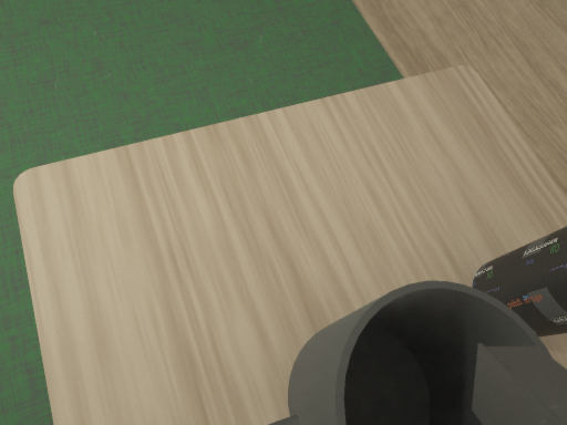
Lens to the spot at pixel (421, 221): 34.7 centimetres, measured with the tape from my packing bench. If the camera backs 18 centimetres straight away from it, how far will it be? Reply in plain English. That comes to 52.7 centimetres.
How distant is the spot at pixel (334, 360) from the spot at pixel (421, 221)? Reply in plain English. It comes to 20.8 centimetres.
